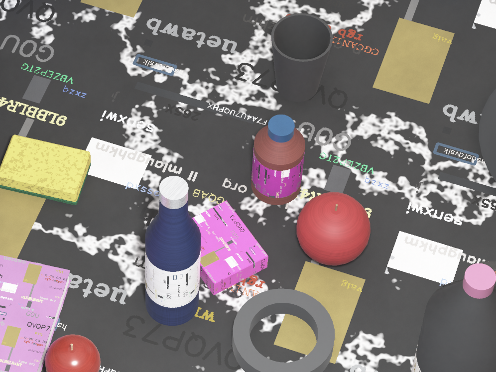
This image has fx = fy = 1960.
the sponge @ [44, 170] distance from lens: 227 centimetres
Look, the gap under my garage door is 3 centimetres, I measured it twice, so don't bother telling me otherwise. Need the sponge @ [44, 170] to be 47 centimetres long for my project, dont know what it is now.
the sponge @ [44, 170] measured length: 10 centimetres
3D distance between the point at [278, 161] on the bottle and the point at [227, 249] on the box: 11 centimetres
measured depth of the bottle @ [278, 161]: 221 centimetres
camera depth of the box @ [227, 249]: 222 centimetres
